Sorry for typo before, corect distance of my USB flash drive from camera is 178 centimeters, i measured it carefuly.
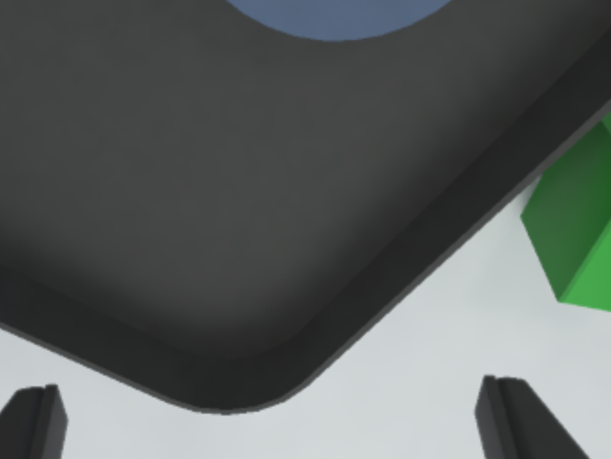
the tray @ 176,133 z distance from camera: 18.5 centimeters
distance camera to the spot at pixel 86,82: 17.7 centimeters
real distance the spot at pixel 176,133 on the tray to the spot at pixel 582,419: 15.8 centimeters
